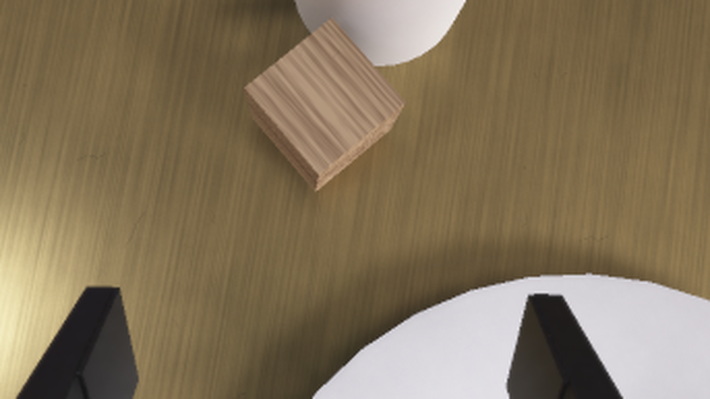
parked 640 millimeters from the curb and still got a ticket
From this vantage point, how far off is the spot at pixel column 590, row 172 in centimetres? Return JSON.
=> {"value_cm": 25.3}
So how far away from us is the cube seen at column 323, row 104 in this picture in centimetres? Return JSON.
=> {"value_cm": 20.9}
